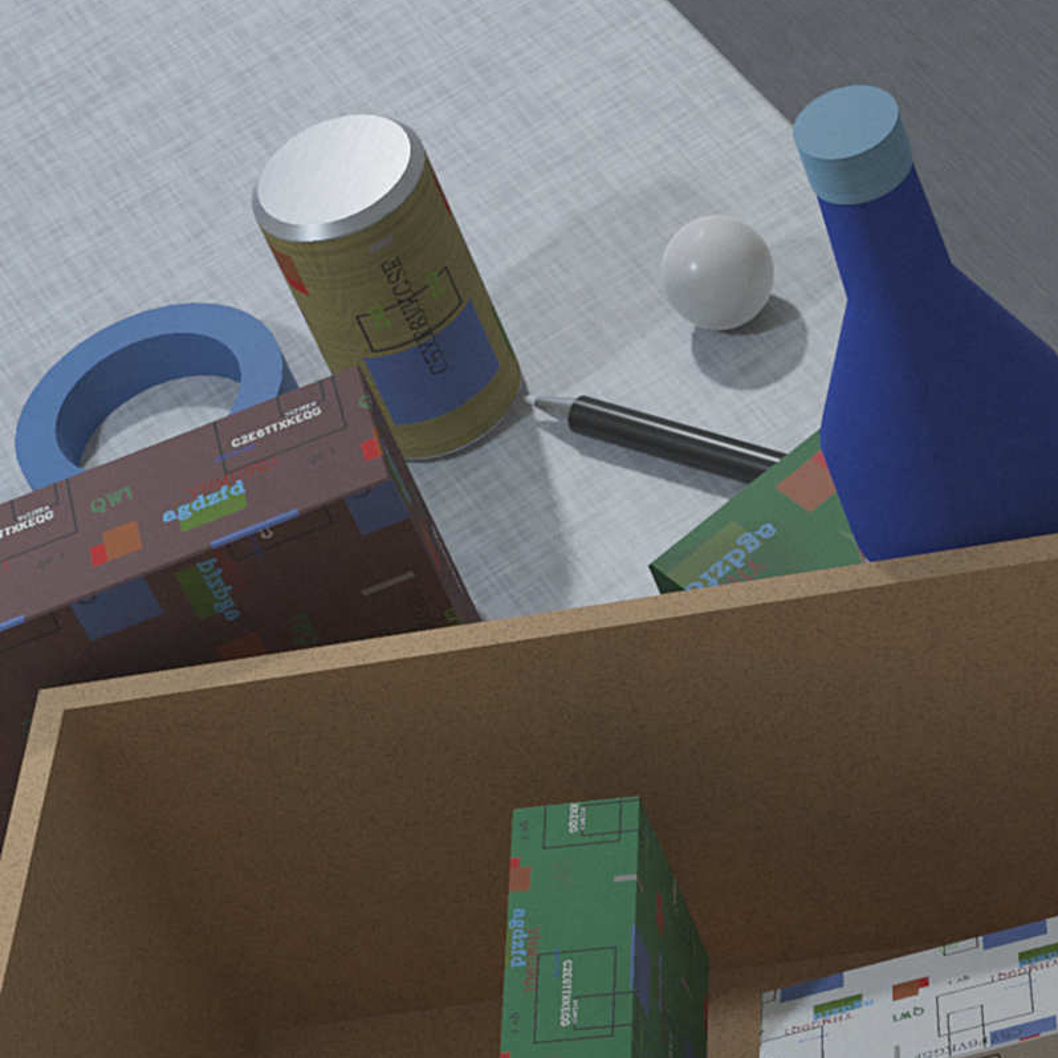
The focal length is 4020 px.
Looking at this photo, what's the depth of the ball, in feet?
~4.9 ft
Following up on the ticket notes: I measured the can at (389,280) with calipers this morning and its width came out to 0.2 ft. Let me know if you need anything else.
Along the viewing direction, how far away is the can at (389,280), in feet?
~4.5 ft
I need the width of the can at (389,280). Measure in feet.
0.2 ft
